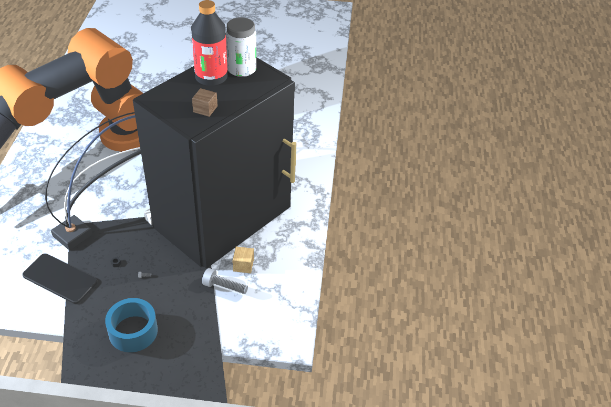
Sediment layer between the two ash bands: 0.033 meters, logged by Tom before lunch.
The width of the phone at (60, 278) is 0.07 meters.
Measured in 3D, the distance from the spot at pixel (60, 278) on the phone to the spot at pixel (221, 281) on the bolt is 0.35 meters.
